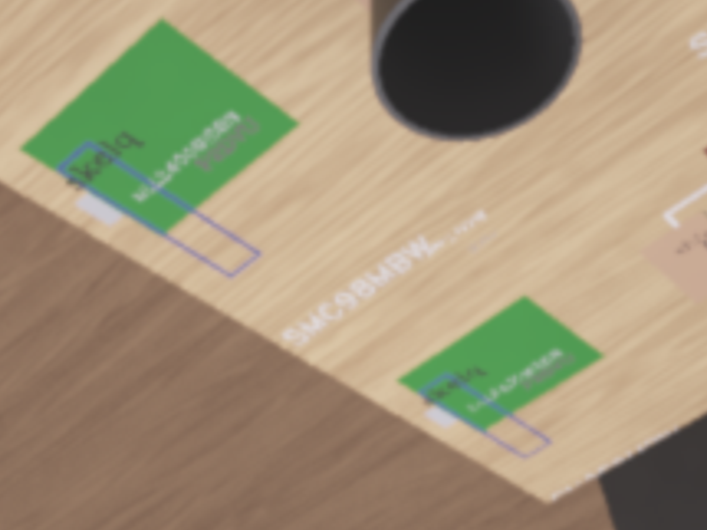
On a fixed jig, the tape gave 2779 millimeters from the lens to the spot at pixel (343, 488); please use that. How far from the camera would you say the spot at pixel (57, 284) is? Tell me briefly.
2197 millimeters from the camera.

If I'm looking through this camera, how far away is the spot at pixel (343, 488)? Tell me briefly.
Depth: 2779 millimeters.

